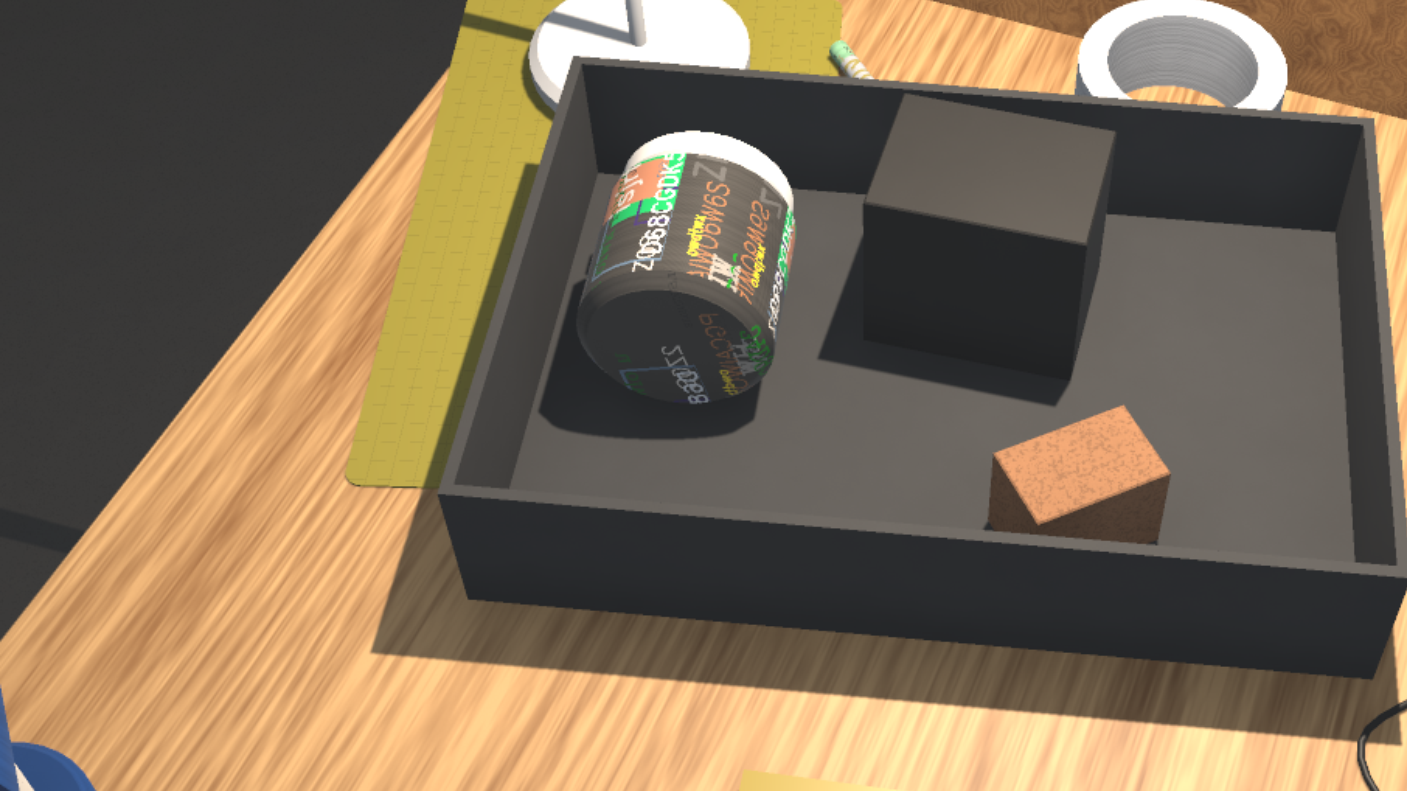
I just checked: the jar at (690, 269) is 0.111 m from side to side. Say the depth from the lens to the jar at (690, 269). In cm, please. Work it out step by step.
Actual size = 11.1 cm, as given
Opposite edges: (597, 244), (784, 290)
Size in the image = √((784 − 597)² + (290 − 244)²) = 193 px
Focal length ≈ 1950 px
Distance from the camera = focal length × actual size / size in the image = 1950 × 11.1 / 193 = 112.2 cm
